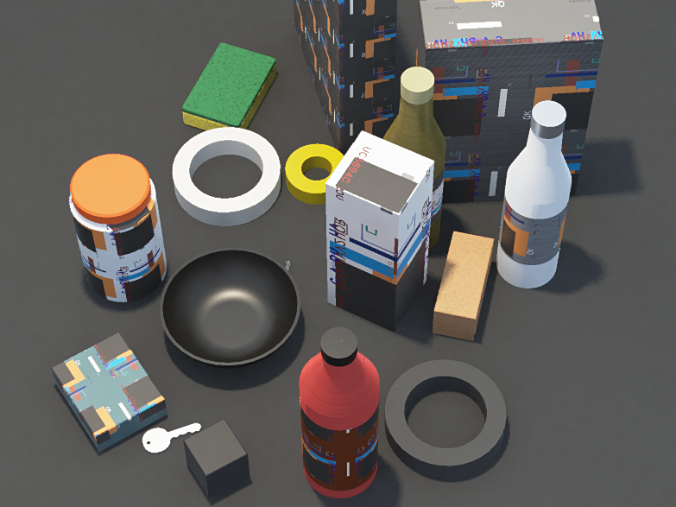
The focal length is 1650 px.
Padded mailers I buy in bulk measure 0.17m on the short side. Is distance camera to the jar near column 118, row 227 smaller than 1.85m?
yes

